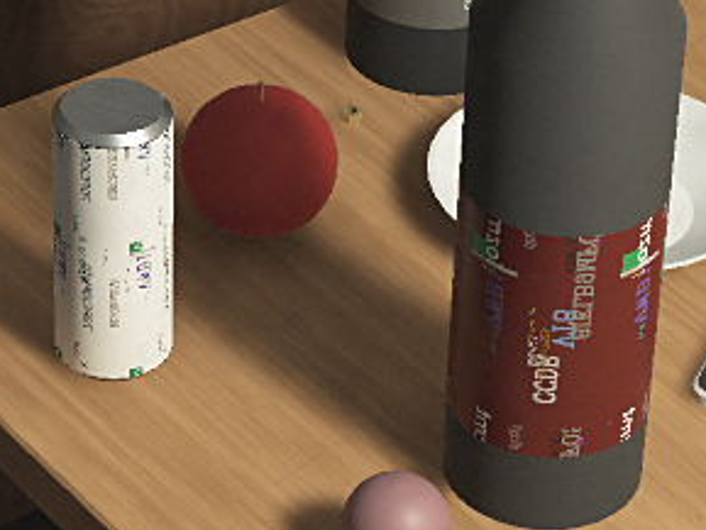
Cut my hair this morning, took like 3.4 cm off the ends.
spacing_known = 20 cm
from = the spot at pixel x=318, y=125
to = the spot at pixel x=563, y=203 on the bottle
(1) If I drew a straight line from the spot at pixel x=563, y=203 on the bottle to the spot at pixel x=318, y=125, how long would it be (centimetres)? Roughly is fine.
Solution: 20 cm.
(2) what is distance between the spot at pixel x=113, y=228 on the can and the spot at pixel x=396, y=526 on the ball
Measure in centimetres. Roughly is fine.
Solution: 14 cm.
